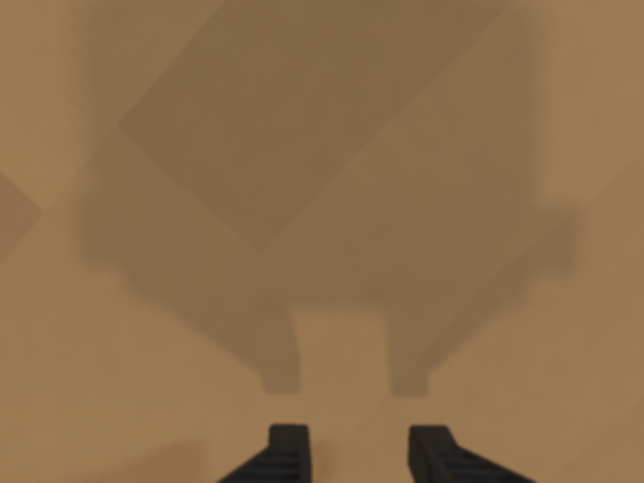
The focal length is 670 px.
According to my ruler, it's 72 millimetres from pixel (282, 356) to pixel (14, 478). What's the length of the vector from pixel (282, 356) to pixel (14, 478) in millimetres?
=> 72
